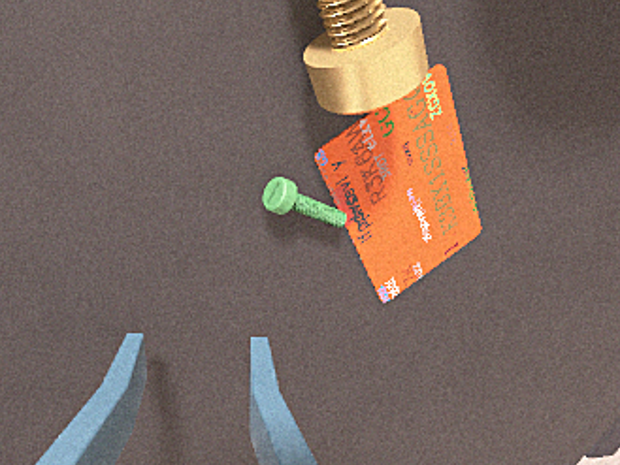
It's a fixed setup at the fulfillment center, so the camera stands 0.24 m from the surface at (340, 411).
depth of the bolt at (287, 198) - 0.146 m
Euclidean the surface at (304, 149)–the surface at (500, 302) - 0.156 m
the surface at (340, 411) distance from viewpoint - 0.24 m
